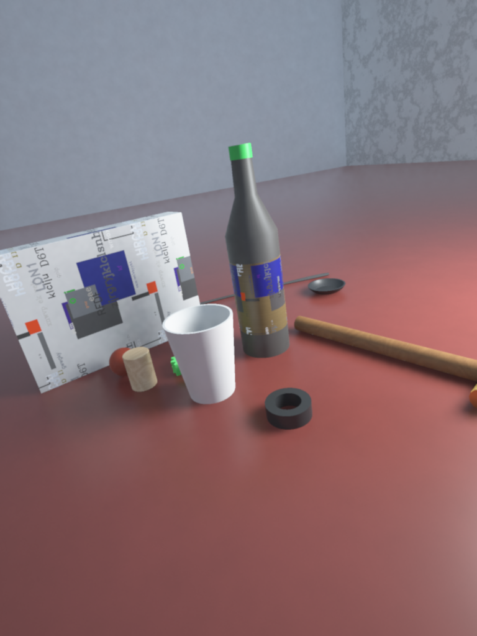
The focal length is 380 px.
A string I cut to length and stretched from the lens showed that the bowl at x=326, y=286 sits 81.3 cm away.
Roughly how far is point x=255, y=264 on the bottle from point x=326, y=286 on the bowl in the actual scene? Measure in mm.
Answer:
337 mm
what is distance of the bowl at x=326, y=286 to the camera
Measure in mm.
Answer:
813 mm
